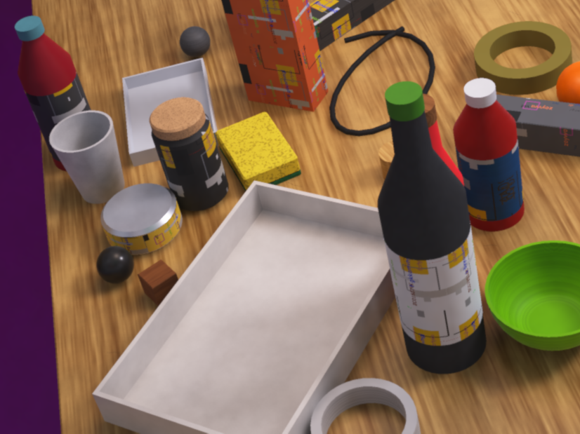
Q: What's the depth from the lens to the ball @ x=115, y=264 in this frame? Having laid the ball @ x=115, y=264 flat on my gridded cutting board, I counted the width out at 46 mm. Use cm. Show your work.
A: True size ≈ 4.6 cm (your figure)
Edges: (96, 265), (133, 265)
Size in pixels = 133 - 96 = 37 px
Focal length ≈ 1260 px
Depth = focal length × true size / size in pixels = 1260 × 4.6 / 37 = 156.6 cm
